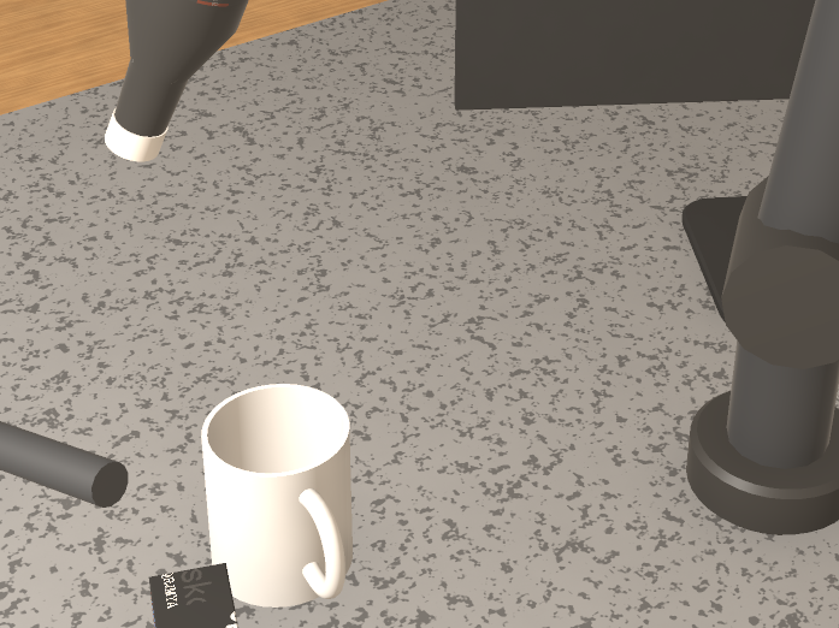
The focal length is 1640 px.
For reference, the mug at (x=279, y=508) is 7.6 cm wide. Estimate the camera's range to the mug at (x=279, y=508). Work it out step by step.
Real span = 7.6 cm (given)
Edges: (207, 501), (350, 489)
Apparent span = √((350 - 207)² + (501 - 489)²) = 144 px
Distance = focal length · real span / apparent span = 1640 · 7.6 / 144 = 86.6 cm
